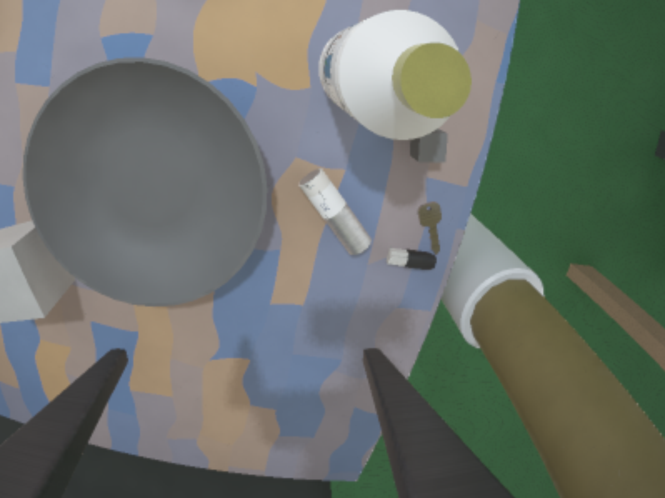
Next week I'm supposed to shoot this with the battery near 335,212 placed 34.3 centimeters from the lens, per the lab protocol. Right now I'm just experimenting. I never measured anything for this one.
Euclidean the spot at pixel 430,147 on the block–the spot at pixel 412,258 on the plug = 9.3 centimeters
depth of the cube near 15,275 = 25.4 centimeters
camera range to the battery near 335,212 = 30.7 centimeters
